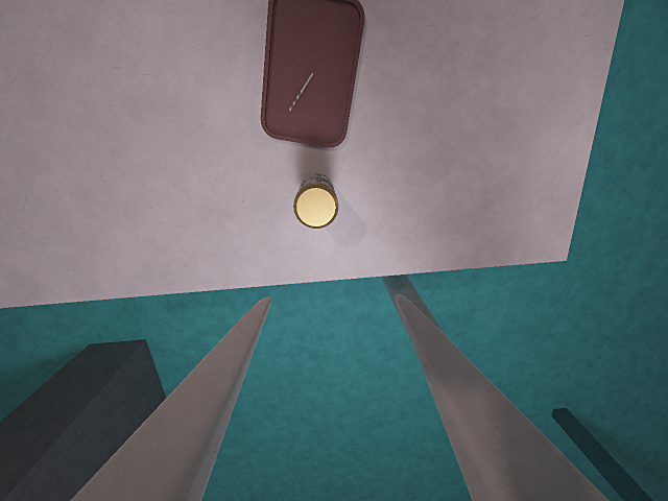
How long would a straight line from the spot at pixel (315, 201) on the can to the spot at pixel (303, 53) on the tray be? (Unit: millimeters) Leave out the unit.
222

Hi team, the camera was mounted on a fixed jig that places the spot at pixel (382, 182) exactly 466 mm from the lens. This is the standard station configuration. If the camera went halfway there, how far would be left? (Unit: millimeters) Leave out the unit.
233

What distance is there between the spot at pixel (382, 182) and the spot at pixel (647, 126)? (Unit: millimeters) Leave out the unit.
1367

